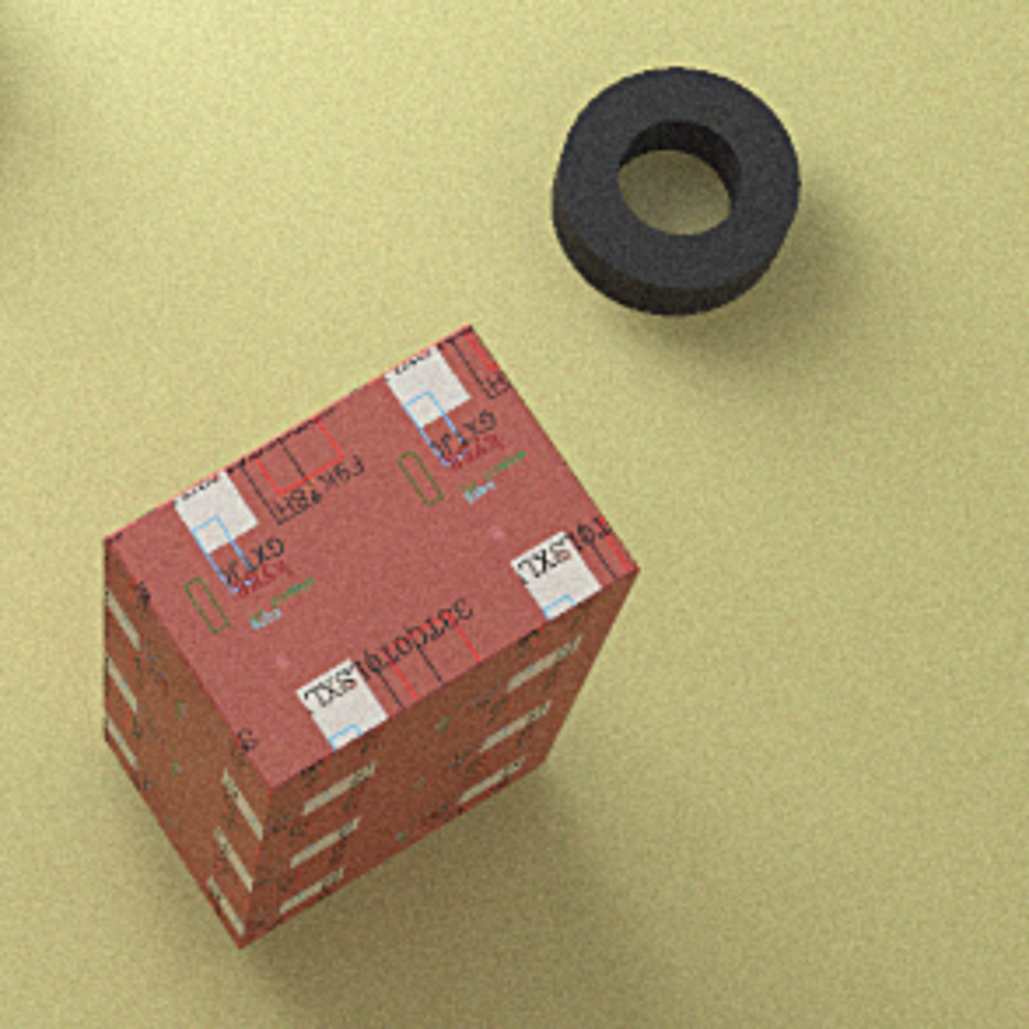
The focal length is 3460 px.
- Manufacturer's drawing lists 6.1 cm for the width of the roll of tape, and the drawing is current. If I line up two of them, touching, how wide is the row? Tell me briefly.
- That would be 12.2 cm.
